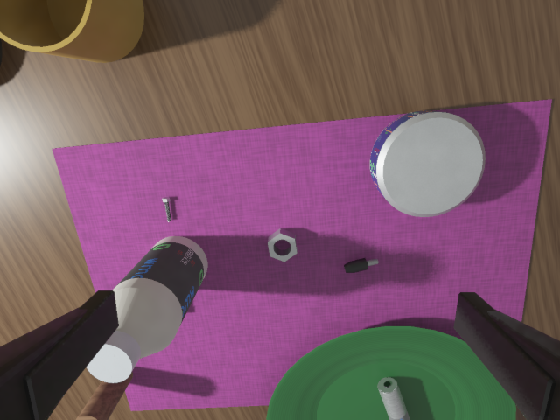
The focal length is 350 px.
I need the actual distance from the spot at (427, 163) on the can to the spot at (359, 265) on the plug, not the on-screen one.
about 0.114 m

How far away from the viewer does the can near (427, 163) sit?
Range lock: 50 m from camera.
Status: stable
It looks closer to 0.272 m, so I'd double-check that 50 m.

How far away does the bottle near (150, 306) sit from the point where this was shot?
about 0.243 m

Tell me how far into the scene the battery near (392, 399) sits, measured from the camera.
about 0.36 m

